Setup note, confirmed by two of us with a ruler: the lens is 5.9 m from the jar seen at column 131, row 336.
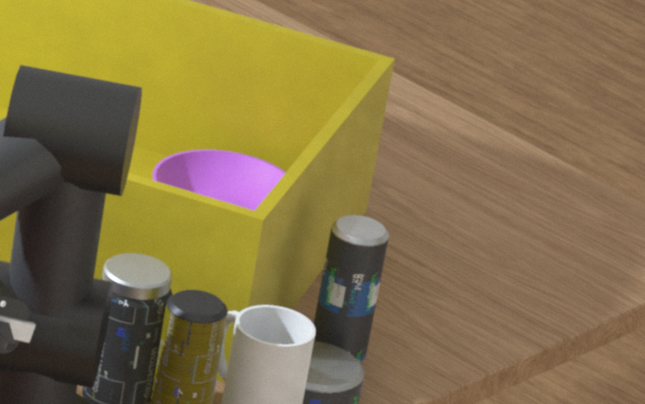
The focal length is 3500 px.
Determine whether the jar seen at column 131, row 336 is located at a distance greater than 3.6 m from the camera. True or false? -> true
